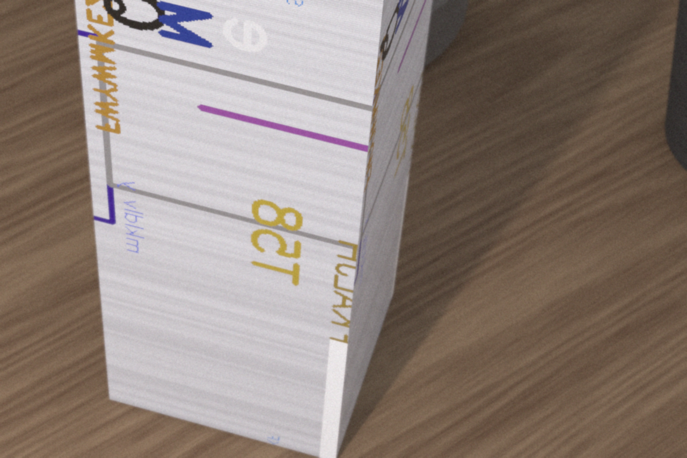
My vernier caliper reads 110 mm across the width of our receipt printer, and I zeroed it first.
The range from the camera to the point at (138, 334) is 473 mm.
